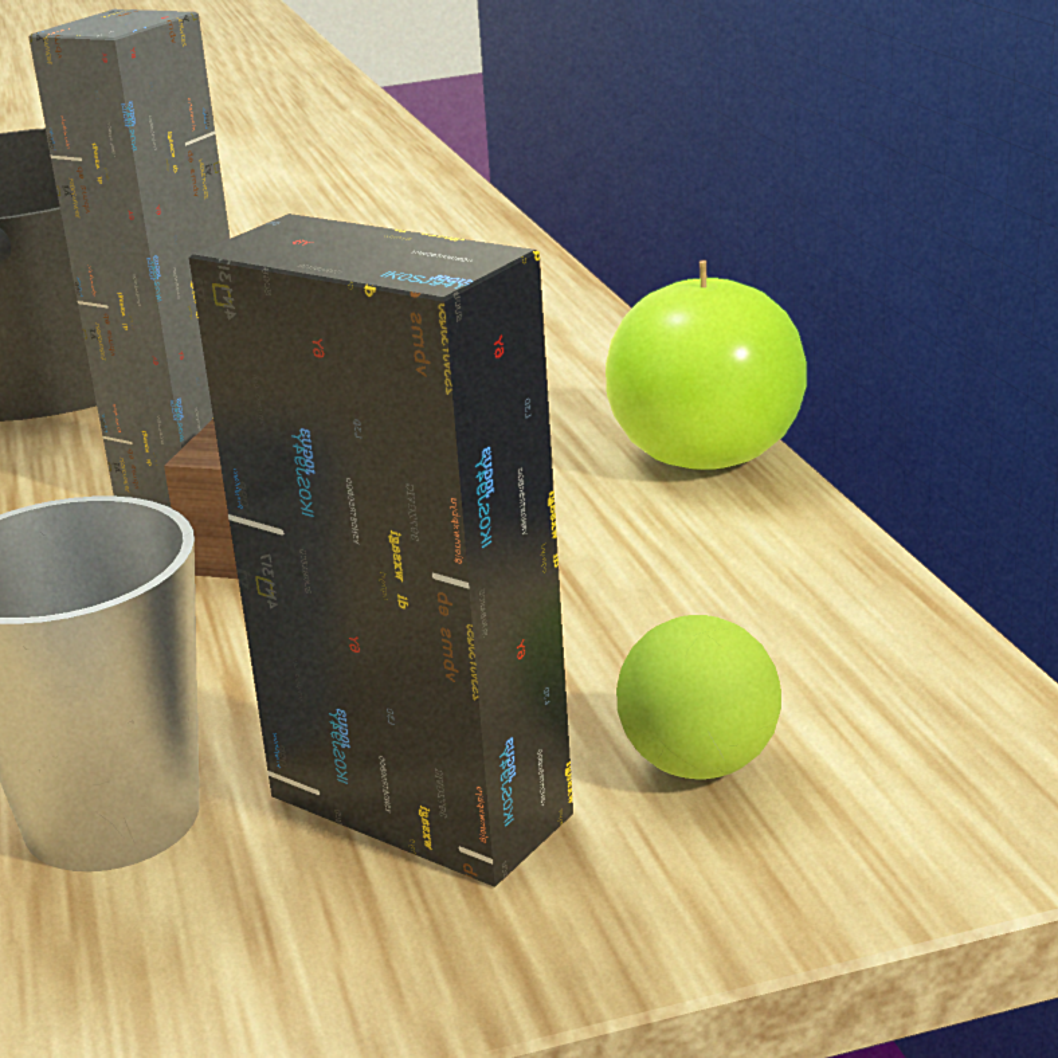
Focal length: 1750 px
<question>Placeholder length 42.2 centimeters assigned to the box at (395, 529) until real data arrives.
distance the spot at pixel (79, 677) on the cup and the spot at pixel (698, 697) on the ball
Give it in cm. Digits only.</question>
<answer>16.8</answer>
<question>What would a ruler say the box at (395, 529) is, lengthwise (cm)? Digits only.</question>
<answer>17.2</answer>
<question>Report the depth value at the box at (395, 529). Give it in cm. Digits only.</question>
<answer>43.9</answer>
